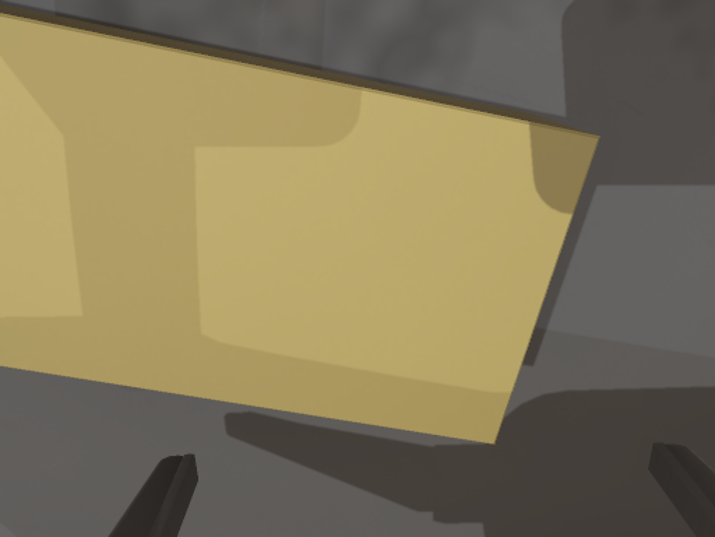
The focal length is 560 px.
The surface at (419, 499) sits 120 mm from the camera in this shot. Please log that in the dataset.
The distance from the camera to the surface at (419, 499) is 120 mm.
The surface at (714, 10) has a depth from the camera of 86 mm.
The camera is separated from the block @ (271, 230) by 69 mm.
